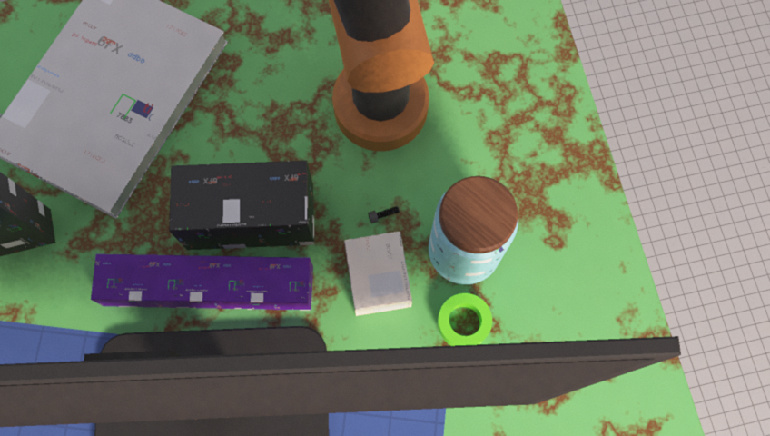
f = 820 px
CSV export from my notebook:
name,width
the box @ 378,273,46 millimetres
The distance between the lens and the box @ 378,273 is 672 millimetres.
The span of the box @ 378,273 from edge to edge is 46 millimetres.
